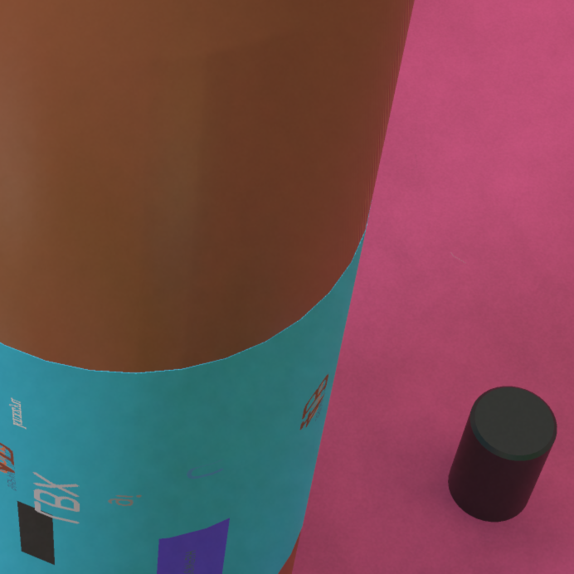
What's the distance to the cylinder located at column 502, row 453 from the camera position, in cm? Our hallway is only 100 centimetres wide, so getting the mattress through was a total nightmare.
40.9 cm
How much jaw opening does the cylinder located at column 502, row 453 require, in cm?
2.1 cm
